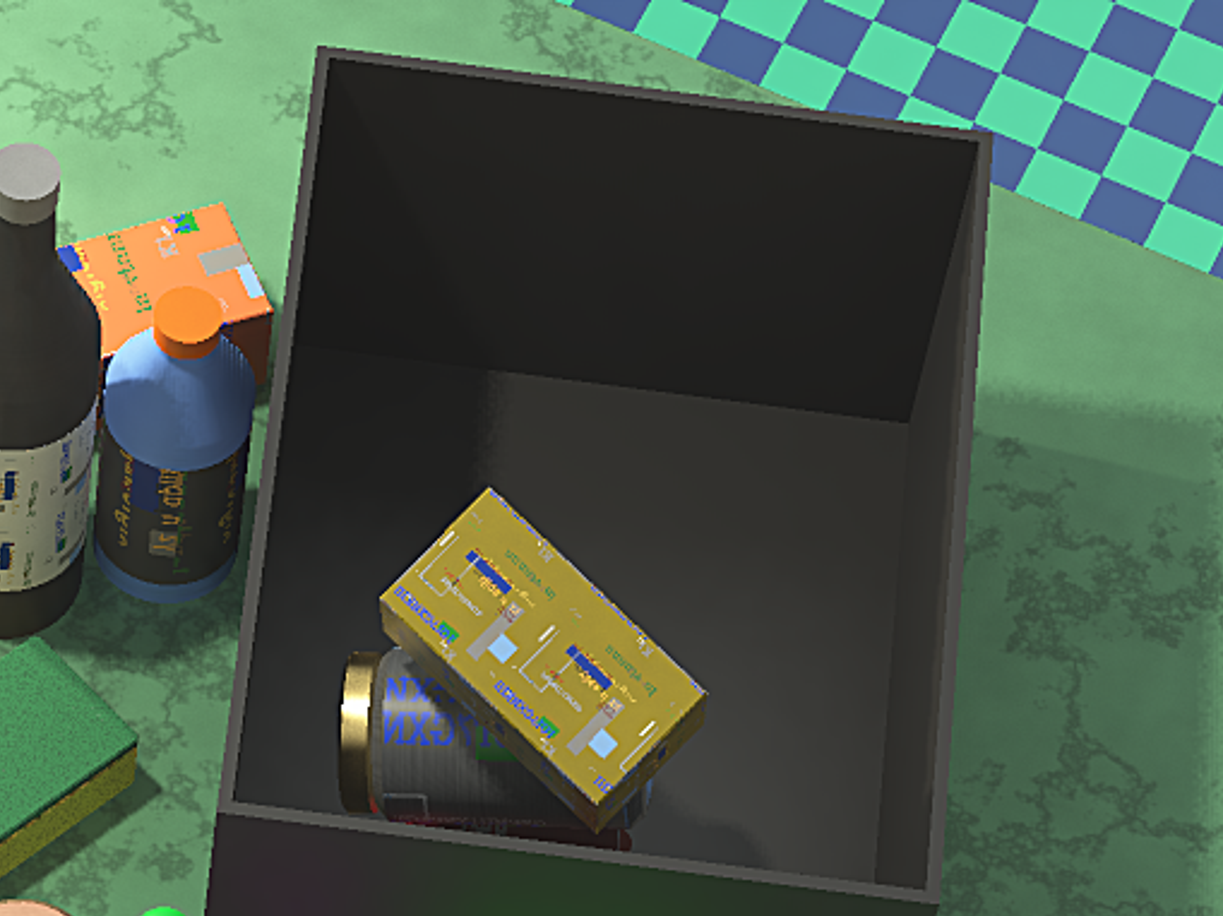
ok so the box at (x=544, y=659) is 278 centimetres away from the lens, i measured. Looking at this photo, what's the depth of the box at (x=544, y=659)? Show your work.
Depth ≈ 278.0 cm (given)
No estimate is needed, so the answer is 278.0 cm.
